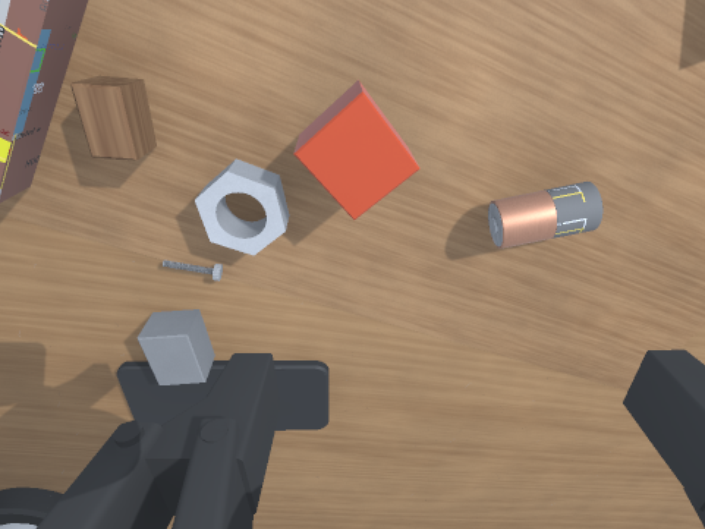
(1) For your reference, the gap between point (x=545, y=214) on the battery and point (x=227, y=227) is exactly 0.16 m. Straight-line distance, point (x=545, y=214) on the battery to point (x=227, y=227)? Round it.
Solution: 0.16 m.
